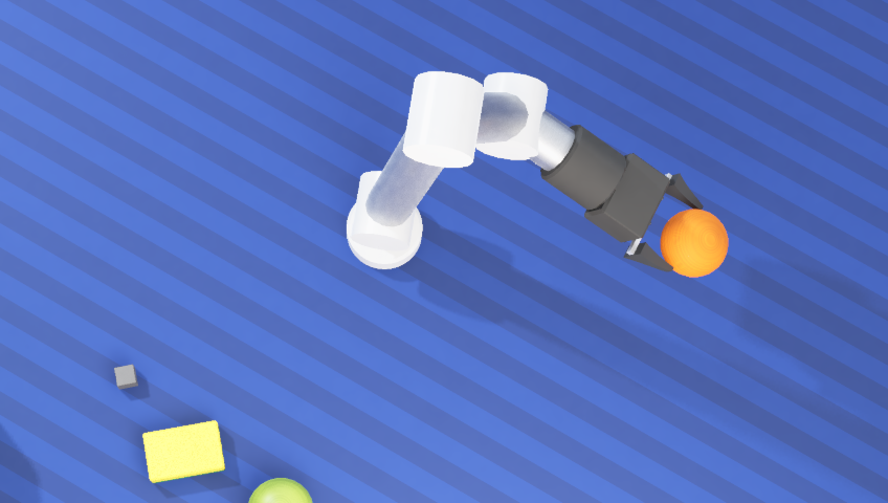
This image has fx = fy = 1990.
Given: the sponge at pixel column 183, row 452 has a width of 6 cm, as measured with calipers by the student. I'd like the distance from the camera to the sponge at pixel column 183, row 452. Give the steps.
Physical size = 6.0 cm (as stated)
Endpoints: (179, 426), (188, 476)
Size in pixels = √((188 - 179)² + (476 - 426)²) = 51 px
Distance = focal length · physical size / size in pixels = 1990 · 6.0 / 51 = 234.1 cm
